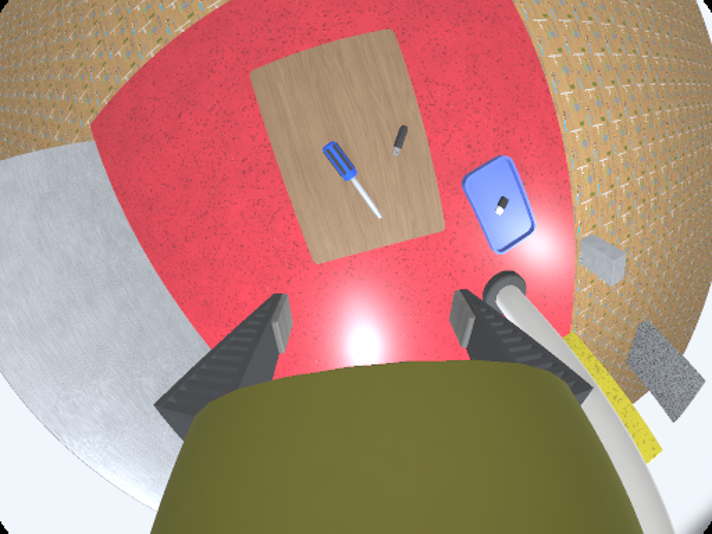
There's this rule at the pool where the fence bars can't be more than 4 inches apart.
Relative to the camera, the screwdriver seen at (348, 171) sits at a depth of 14 inches.
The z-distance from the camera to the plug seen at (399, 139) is 14 inches.
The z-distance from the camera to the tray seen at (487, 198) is 15 inches.
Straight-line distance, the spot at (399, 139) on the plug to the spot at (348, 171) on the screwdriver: 3 inches.
